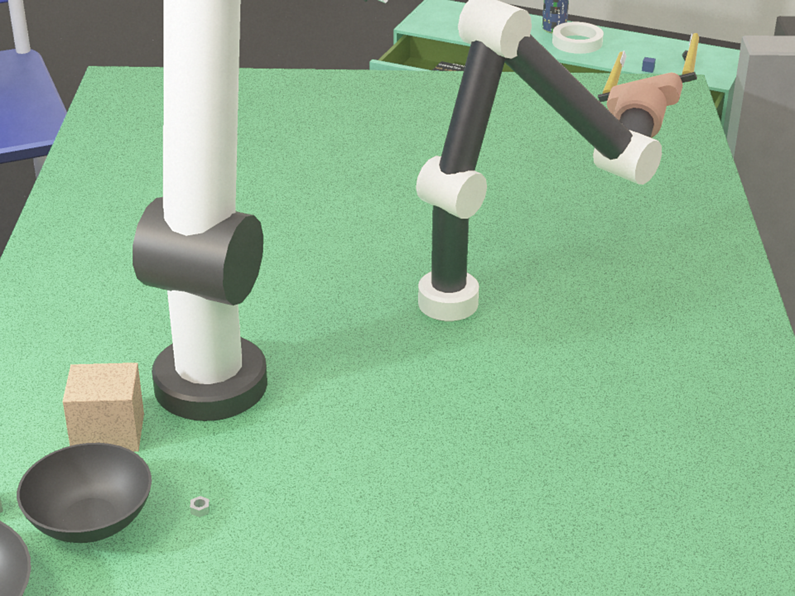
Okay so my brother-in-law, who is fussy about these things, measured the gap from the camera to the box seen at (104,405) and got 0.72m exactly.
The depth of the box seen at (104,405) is 0.72m.
